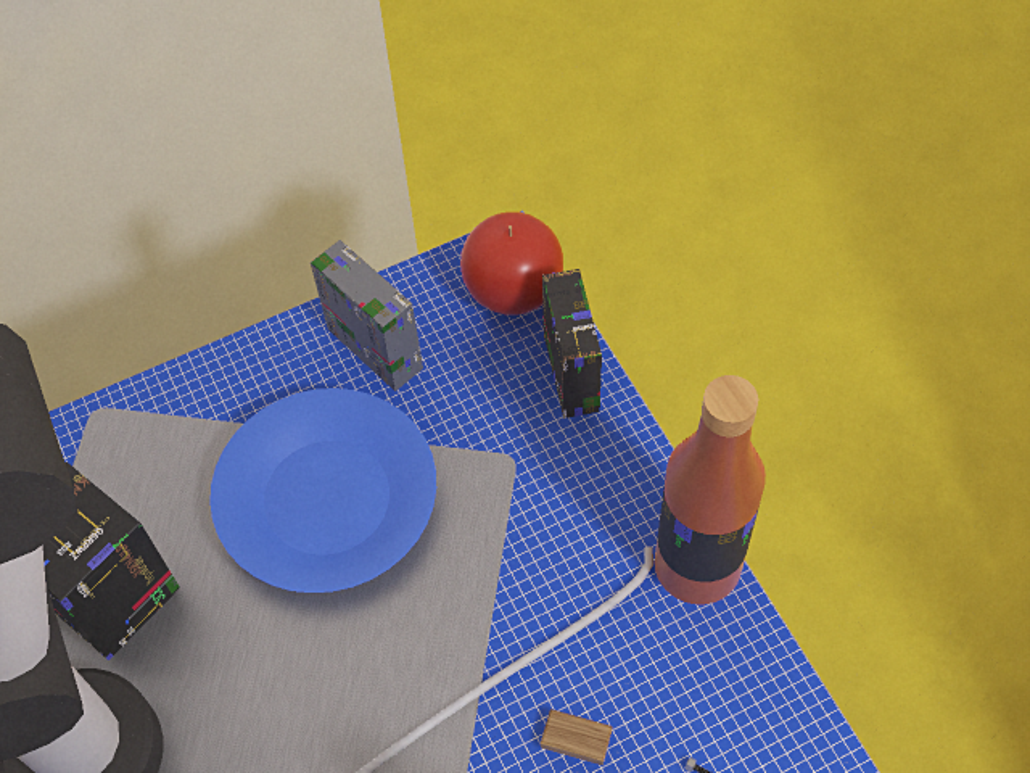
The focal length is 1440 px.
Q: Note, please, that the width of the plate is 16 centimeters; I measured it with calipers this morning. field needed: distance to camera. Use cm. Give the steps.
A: Physical size ≈ 16.0 cm (given)
Endpoints: (211, 490), (435, 490)
Size in the image = 435 - 211 = 224 px
Distance = focal length * physical size / size in the image = 1440 * 16.0 / 224 = 102.9 cm
